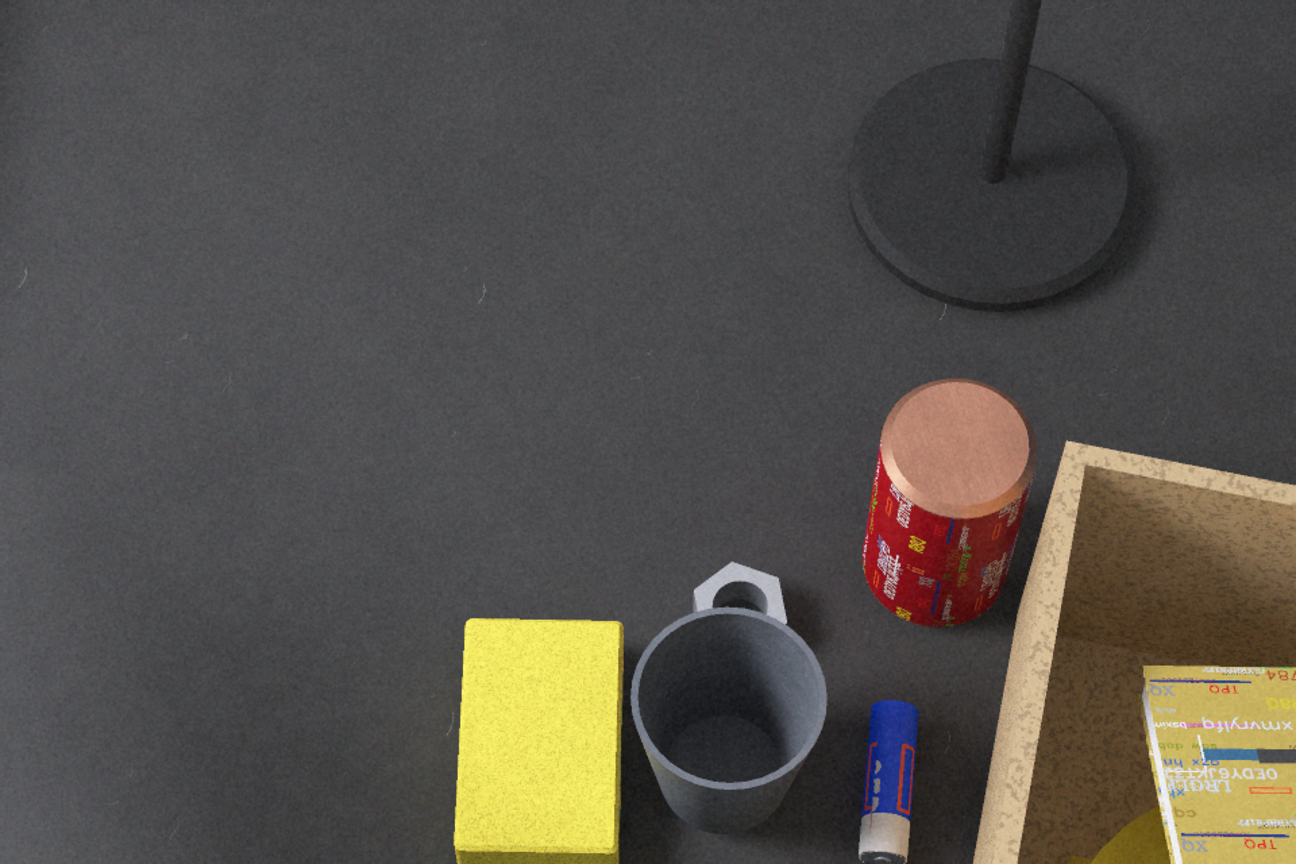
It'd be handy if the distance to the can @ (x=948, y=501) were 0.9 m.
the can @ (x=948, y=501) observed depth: 1.2 m.
